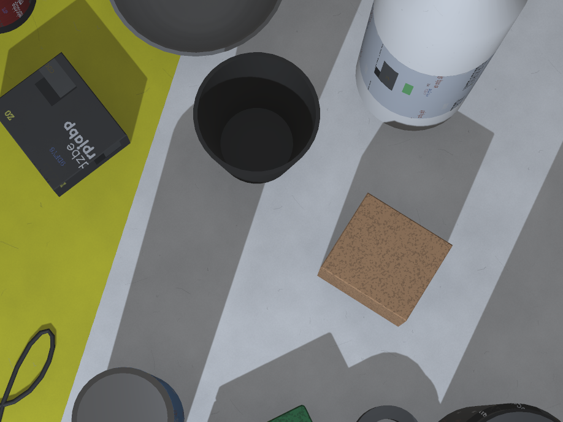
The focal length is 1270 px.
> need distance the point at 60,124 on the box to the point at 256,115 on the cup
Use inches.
5.8
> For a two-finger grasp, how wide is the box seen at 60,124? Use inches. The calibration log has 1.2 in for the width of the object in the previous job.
2.6
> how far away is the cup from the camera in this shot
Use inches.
38.2
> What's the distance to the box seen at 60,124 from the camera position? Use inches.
37.2
